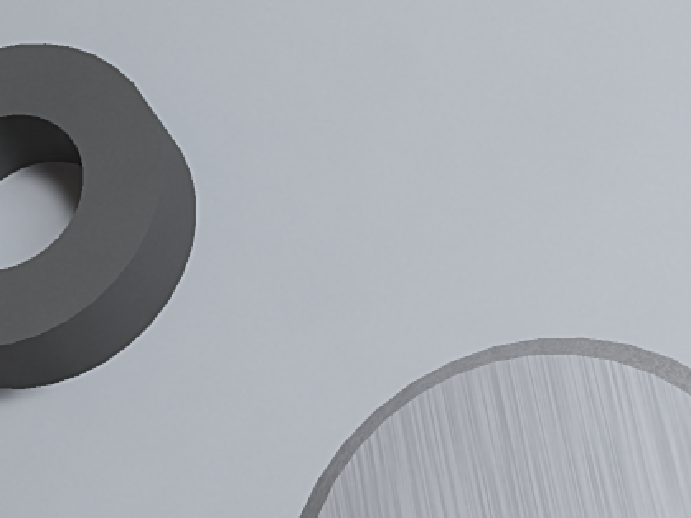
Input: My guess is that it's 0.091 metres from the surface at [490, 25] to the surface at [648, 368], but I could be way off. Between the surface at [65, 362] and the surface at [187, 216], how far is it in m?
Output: 0.035 metres.
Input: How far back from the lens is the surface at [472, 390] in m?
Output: 0.334 metres.
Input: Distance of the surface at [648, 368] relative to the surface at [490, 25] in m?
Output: 0.181 metres.
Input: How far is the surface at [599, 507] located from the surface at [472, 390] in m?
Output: 0.023 metres.
